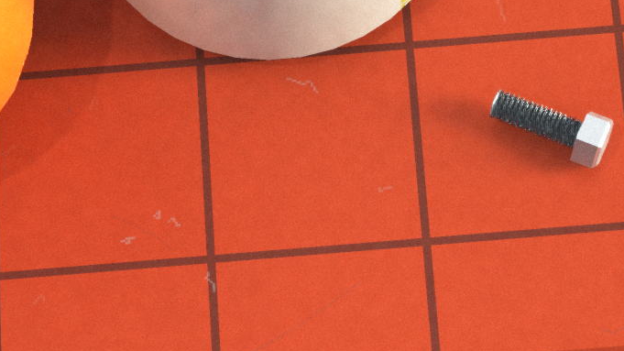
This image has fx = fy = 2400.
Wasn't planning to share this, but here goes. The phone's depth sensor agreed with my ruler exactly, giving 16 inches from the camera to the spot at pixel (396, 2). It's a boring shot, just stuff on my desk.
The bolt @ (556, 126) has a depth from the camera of 16 inches.
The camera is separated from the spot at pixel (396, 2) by 16 inches.
